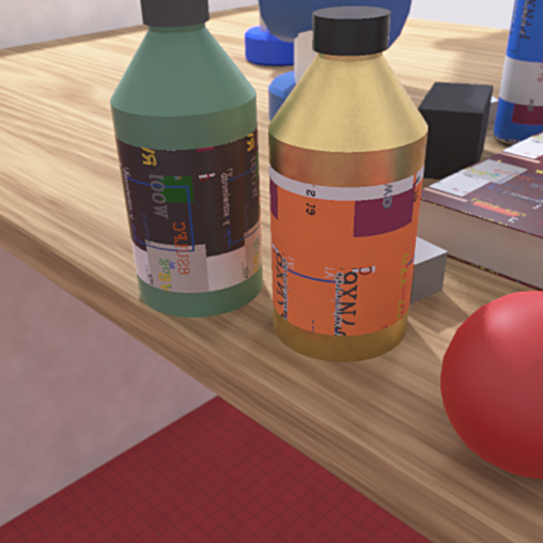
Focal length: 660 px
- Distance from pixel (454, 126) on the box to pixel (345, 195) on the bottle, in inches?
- 9.7 inches
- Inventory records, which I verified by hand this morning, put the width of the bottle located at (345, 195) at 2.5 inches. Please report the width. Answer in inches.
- 2.5 inches
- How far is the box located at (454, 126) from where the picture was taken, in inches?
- 18.4 inches
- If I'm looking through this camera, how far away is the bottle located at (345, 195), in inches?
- 10.4 inches
